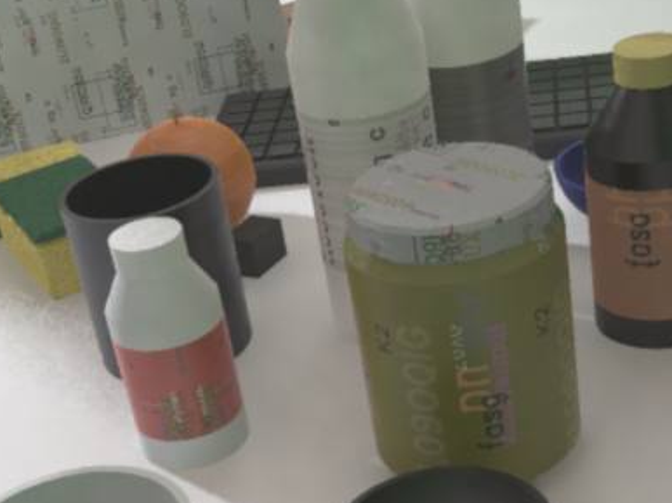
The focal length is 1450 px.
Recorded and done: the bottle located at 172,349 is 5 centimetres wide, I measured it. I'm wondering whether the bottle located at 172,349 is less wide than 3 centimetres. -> No.
